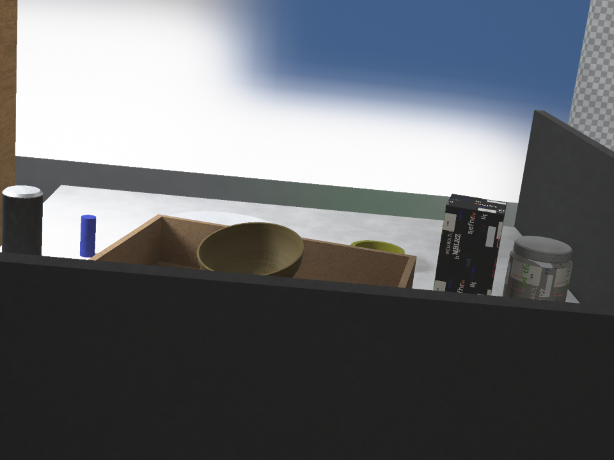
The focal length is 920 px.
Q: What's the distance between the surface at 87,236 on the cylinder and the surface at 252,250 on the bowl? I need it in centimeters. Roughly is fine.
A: 27 centimetres.
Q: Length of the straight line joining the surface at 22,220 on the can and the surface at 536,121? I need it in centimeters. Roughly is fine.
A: 101 centimetres.
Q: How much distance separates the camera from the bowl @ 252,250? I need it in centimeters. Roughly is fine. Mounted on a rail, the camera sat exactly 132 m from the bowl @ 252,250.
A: About 132 centimetres, going by the photo. Is 132 m a typo?
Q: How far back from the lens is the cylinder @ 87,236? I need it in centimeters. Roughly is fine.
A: 140 centimetres.
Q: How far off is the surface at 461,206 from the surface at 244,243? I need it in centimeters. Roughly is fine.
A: 33 centimetres.
